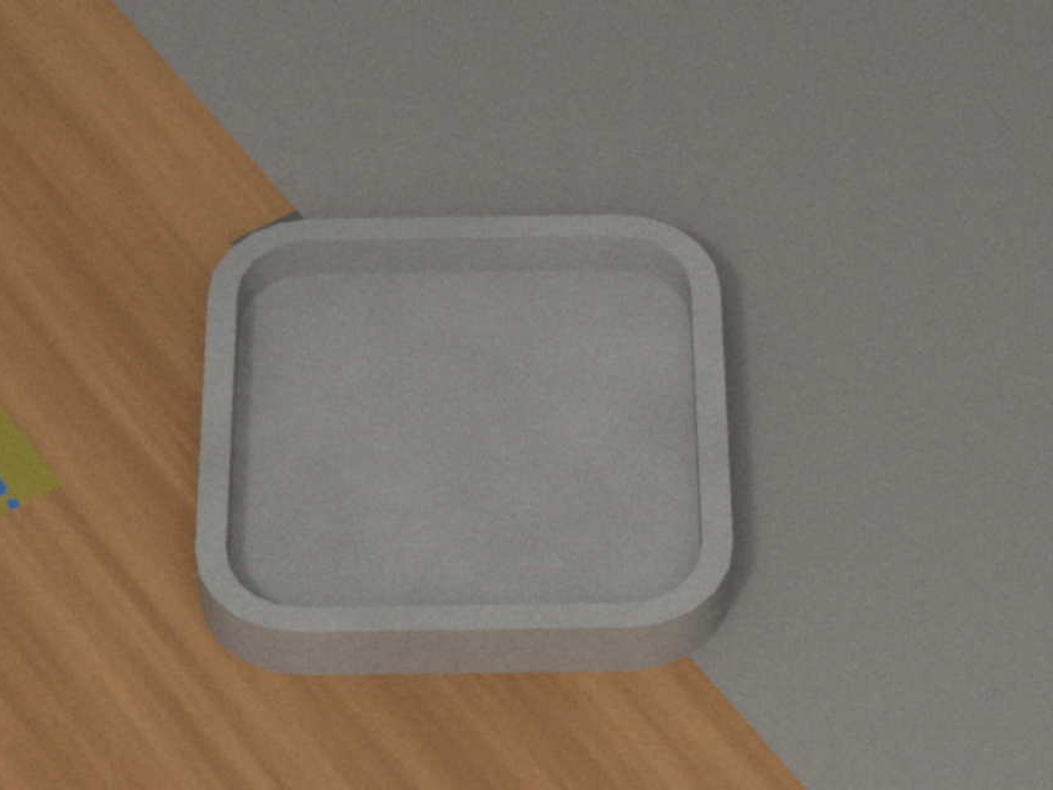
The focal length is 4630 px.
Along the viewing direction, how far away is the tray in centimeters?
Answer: 86.3
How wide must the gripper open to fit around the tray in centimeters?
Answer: 9.7
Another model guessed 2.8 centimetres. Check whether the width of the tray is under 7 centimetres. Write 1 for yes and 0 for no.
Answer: 0
